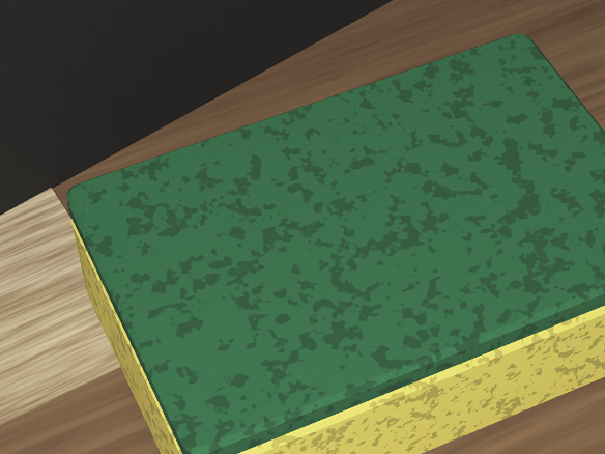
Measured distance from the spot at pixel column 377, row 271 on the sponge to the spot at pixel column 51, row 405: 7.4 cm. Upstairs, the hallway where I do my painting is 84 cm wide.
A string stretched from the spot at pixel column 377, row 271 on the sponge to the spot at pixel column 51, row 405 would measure 7.4 cm.
